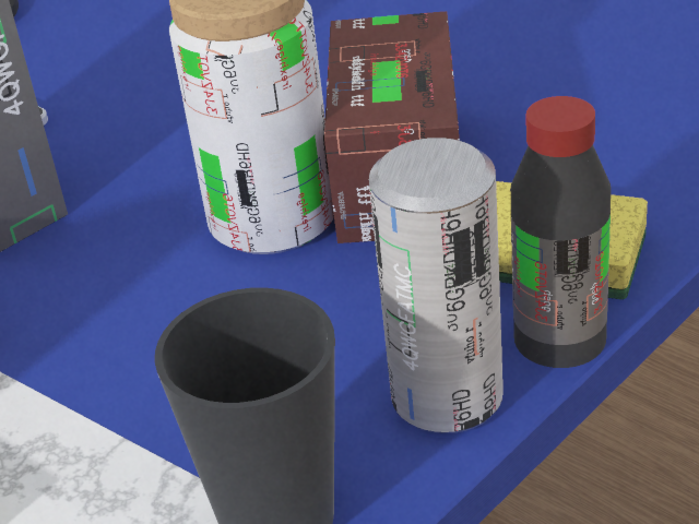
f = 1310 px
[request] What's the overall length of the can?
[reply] approx. 5.4 inches
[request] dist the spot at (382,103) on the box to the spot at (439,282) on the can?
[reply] approx. 7.4 inches
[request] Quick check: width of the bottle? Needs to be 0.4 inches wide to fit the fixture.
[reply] approx. 1.7 inches
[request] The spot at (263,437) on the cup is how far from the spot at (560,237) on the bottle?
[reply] approx. 6.9 inches
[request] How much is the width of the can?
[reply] approx. 2 inches
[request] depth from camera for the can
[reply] approx. 21.7 inches
